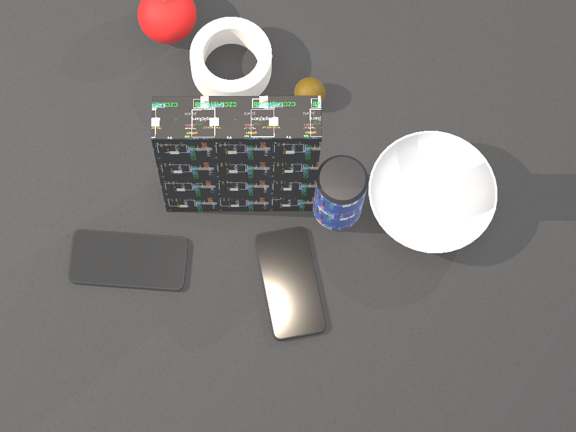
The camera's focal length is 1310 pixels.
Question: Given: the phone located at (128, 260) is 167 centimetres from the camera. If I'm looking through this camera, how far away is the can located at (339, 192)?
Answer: approx. 159 centimetres

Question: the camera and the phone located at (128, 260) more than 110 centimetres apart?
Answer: yes

